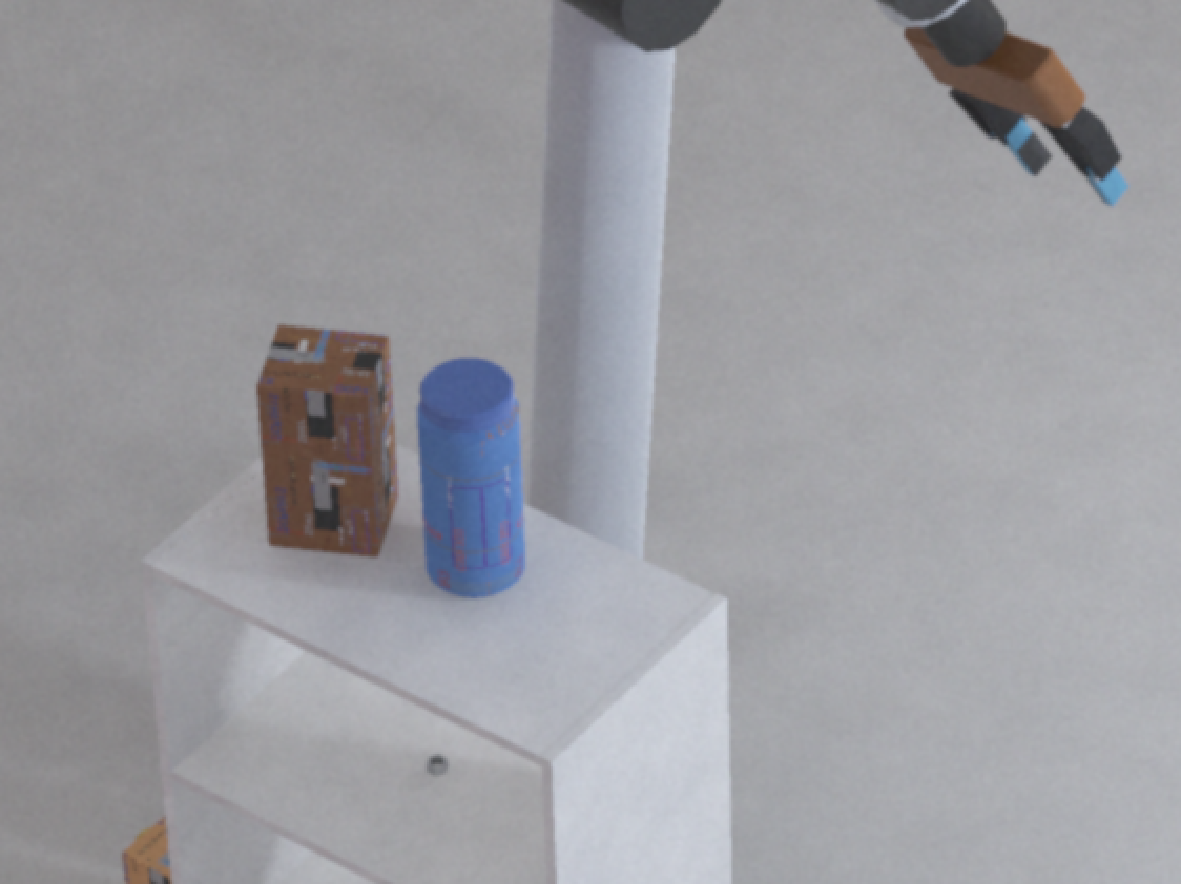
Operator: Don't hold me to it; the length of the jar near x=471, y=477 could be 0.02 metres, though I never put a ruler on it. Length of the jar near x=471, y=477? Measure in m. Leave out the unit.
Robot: 0.16
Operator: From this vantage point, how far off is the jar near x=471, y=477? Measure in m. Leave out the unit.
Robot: 4.17
